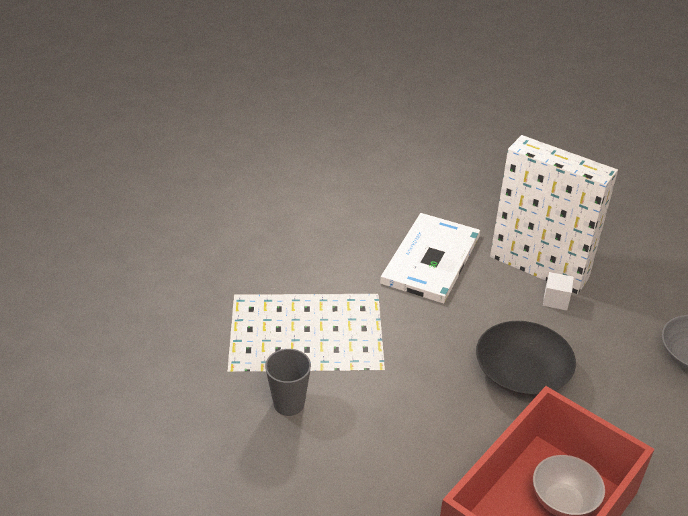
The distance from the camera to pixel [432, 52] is 2.67 meters.
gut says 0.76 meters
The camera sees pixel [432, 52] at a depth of 2.67 meters.
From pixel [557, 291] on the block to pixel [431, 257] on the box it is 0.28 meters.
